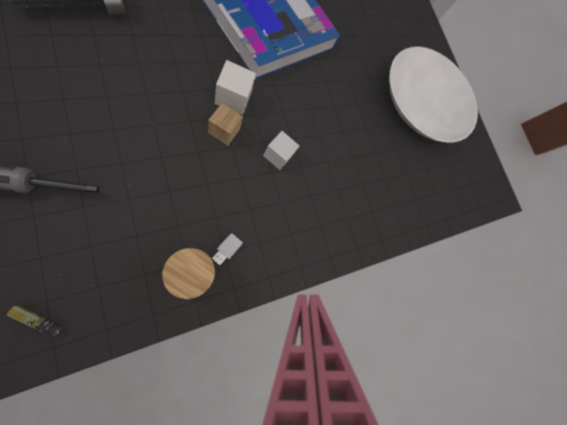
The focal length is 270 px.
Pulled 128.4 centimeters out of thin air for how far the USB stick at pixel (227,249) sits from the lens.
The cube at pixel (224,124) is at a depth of 32.9 centimeters.
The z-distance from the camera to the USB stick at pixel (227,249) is 31.6 centimeters.
